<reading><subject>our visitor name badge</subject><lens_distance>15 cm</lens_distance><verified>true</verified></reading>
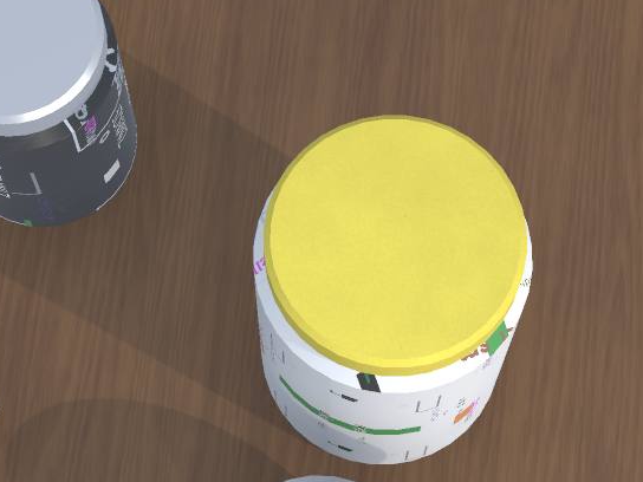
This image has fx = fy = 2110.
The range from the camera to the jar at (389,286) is 60.1 cm.
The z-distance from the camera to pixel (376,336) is 59.7 cm.
